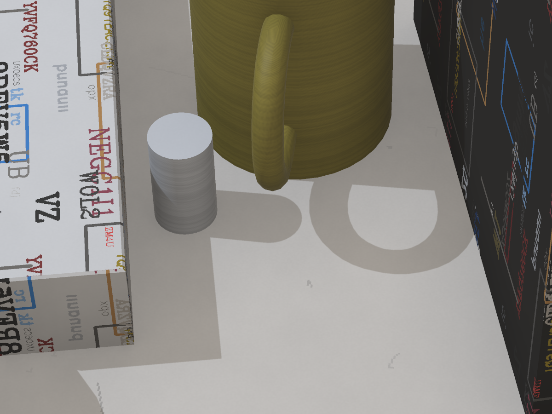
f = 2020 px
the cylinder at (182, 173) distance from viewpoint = 64.7 cm
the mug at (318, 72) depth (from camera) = 64.8 cm
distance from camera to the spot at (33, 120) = 65.4 cm
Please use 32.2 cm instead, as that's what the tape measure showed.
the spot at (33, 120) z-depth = 32.2 cm
